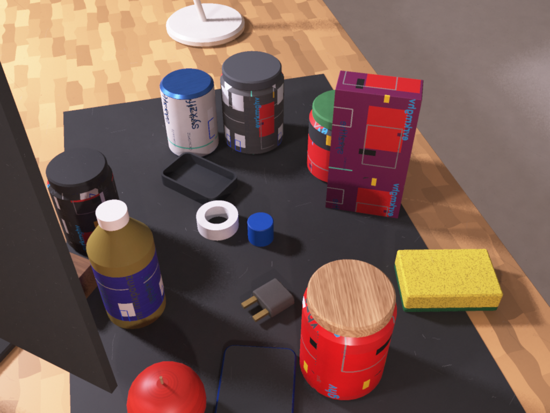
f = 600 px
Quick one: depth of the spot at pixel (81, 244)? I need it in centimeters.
Roughly 72.7 centimetres

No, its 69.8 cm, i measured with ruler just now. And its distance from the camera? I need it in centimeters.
69.8 centimetres

